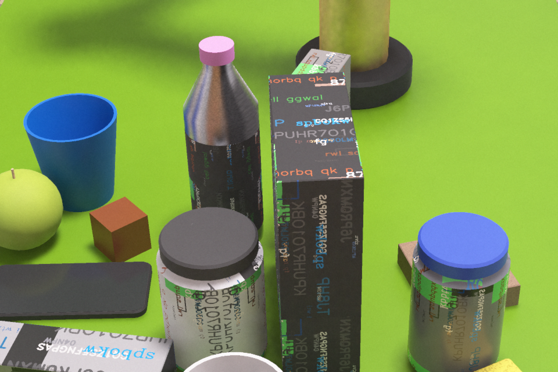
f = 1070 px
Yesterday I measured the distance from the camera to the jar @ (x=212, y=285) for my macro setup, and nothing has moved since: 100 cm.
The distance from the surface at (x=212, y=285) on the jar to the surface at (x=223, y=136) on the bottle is 21 cm.
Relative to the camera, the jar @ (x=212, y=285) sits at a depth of 100 cm.
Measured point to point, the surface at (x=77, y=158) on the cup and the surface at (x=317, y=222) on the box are 41 cm apart.
